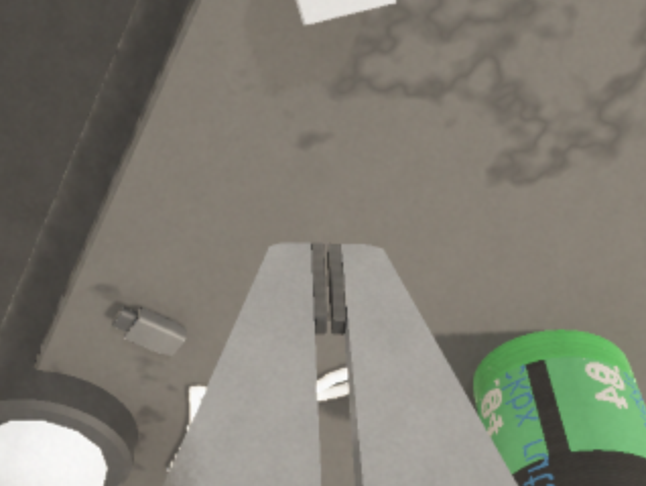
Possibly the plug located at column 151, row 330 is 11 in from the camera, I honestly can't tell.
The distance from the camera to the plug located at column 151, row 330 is 13.8 in.
